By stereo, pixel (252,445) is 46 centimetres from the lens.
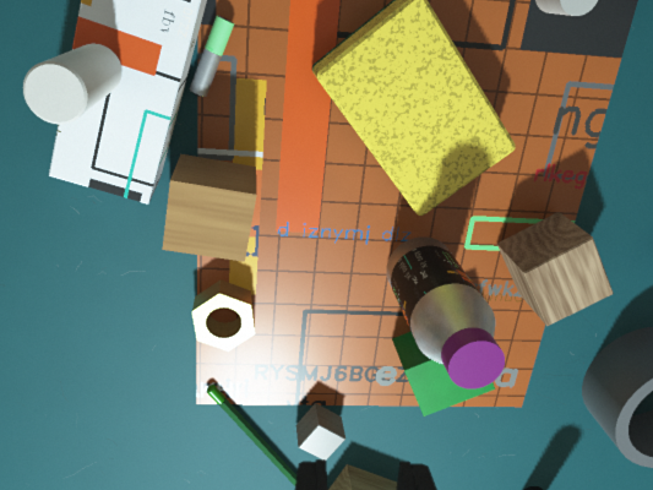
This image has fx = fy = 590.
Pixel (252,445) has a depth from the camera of 46 centimetres.
